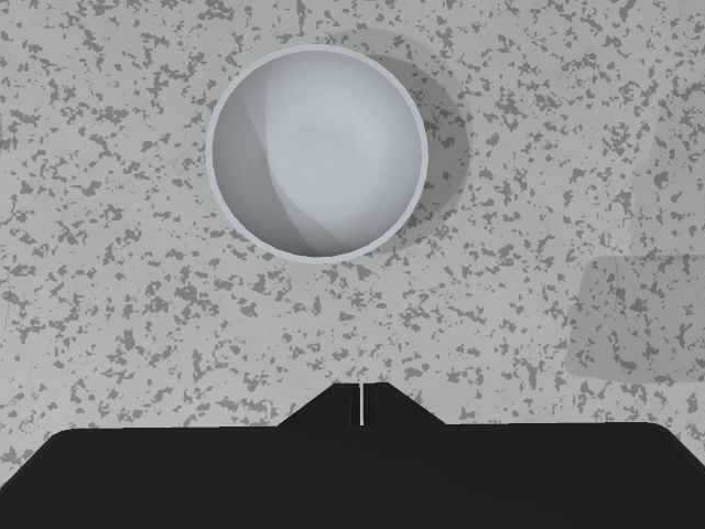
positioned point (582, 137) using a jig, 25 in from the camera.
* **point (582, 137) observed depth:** 25 in
